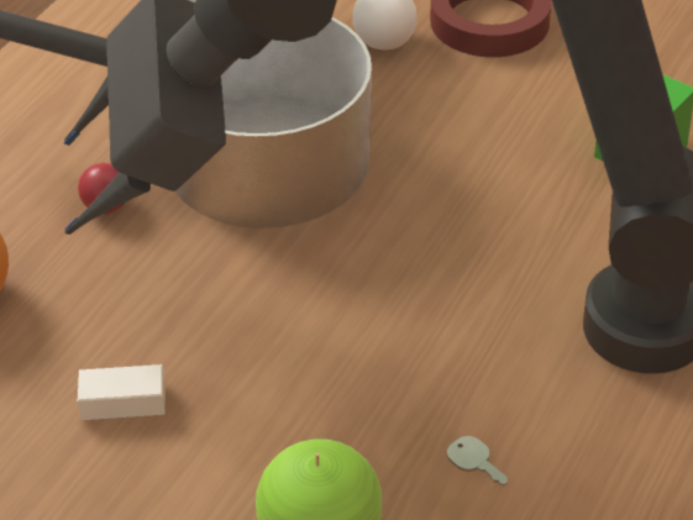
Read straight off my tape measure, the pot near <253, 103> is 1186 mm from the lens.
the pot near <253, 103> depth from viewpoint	1186 mm.
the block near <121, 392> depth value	976 mm.
